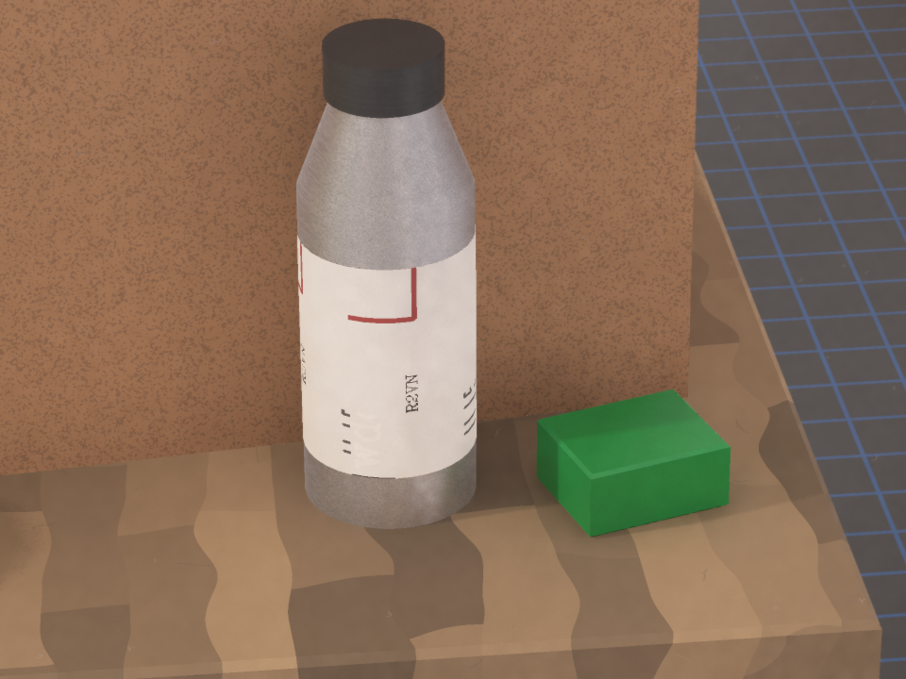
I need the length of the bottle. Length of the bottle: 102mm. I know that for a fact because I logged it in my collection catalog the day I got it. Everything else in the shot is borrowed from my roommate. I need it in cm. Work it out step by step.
Physical size ≈ 10.2 cm (as stated)
There's nothing to calculate: the length is 10.2 cm.
